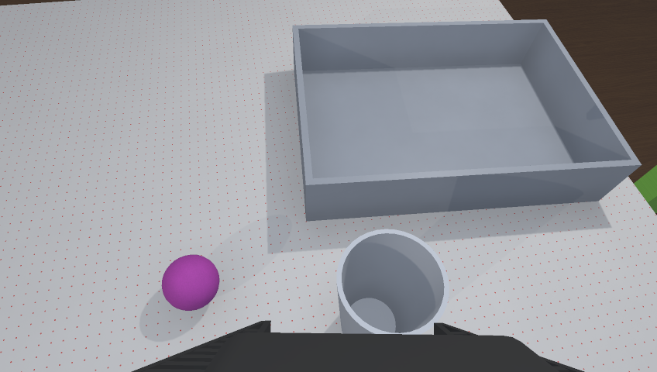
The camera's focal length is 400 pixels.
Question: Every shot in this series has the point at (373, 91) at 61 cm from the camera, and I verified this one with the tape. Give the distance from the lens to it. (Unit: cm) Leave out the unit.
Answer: 61

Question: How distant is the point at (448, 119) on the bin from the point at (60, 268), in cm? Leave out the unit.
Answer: 53.1

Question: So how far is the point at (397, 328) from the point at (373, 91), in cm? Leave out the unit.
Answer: 35.6

